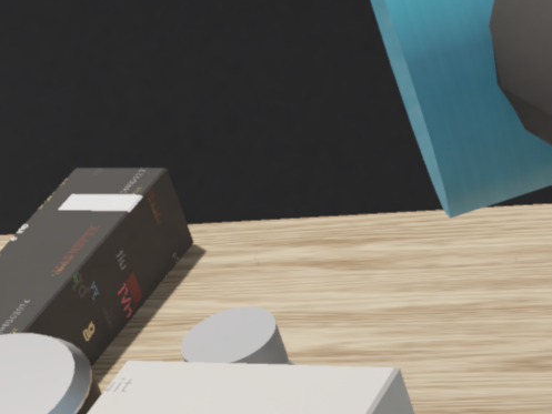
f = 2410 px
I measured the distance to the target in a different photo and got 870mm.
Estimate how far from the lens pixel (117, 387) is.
~520mm
